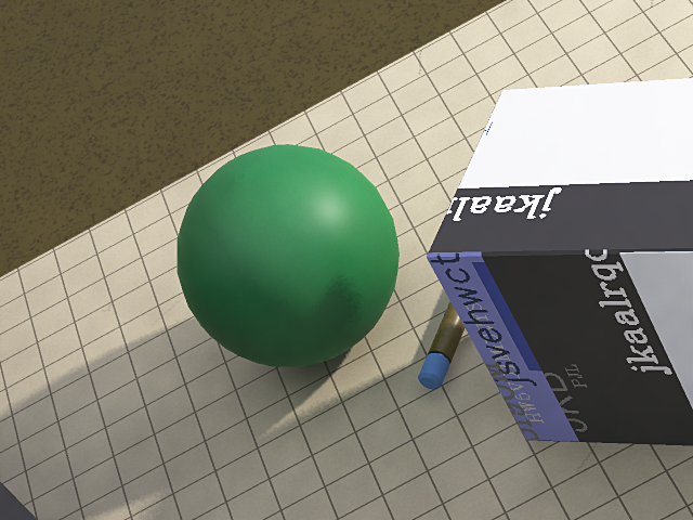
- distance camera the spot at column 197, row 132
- 2247 millimeters.
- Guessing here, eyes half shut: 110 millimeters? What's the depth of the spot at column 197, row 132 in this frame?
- 2247 millimeters.
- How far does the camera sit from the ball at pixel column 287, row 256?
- 629 millimeters.
